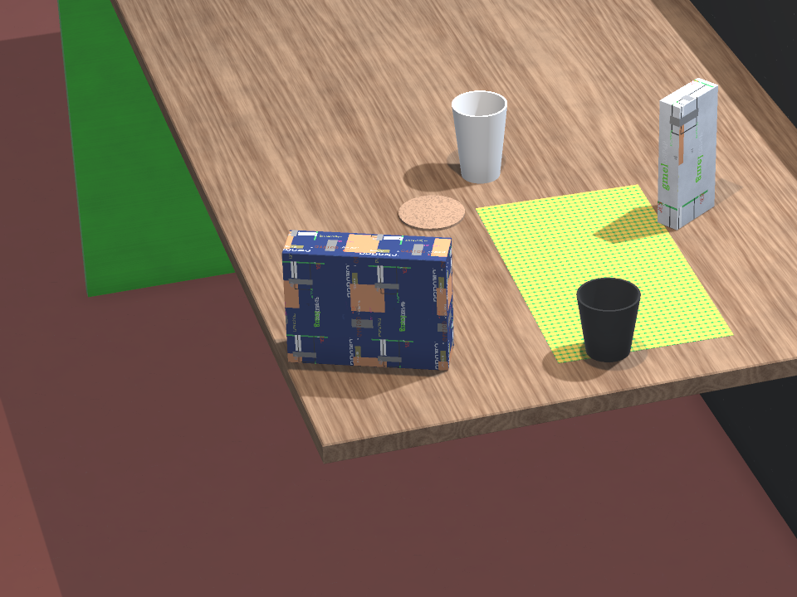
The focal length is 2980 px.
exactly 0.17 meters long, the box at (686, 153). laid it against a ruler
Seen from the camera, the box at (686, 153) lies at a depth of 3.42 meters.
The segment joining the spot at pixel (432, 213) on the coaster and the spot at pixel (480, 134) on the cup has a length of 0.11 meters.
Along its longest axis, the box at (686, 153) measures 0.17 meters.
